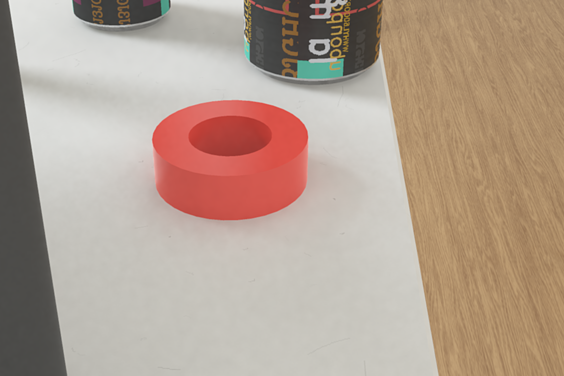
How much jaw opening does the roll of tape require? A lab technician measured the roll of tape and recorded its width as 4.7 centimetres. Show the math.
Physical size ≈ 4.7 cm (from the question)
Answer: 4.7 cm
